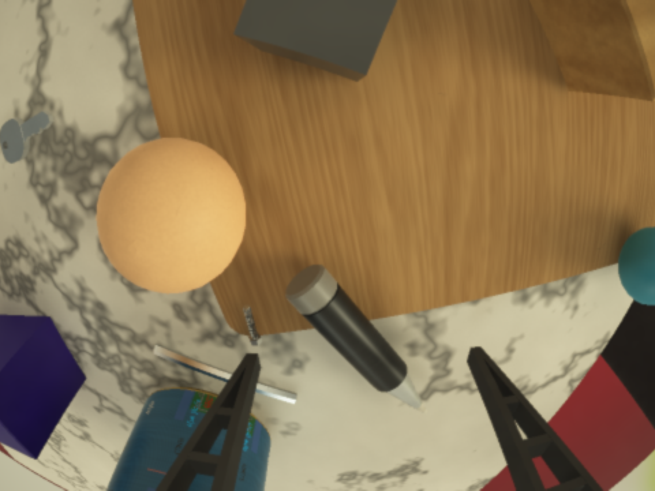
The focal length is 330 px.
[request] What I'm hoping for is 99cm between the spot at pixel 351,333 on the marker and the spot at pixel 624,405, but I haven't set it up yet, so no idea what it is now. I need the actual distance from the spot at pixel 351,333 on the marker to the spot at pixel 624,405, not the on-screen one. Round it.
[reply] Straight line: 267cm.
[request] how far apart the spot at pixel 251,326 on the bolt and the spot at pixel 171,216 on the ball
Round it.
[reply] The distance is about 7cm.
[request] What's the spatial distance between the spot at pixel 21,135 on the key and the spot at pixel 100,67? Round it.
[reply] Close to 5cm.
